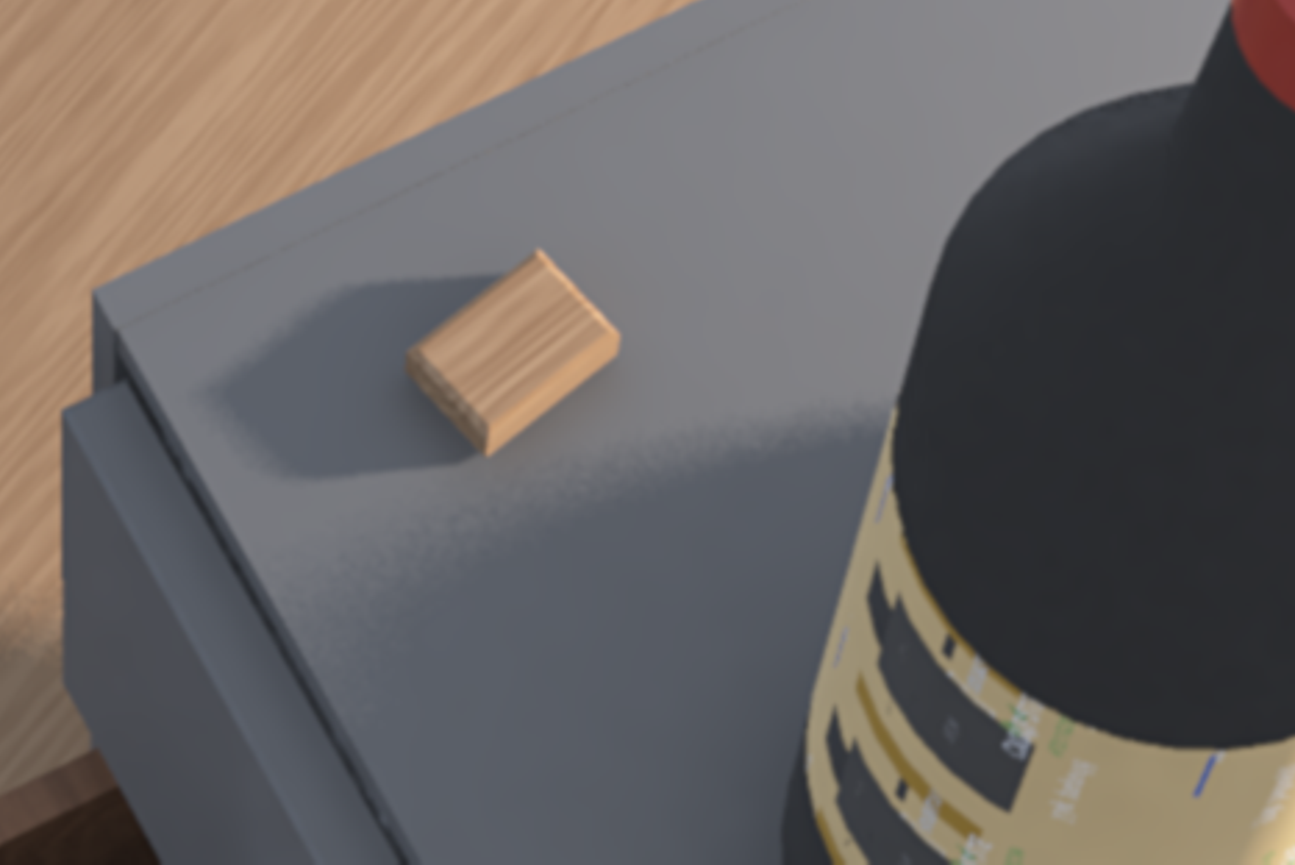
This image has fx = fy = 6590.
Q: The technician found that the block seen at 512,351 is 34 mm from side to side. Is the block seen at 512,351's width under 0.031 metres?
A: no
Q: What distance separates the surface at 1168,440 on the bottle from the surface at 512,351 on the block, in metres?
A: 0.286 metres
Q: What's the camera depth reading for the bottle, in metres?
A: 0.95 metres
